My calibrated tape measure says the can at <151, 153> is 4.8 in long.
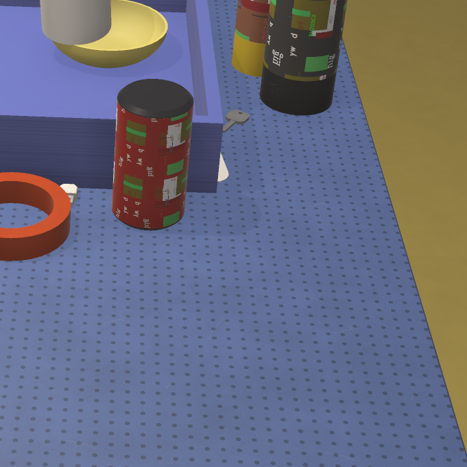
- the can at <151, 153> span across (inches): 2.3
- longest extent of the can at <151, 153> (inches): 4.8
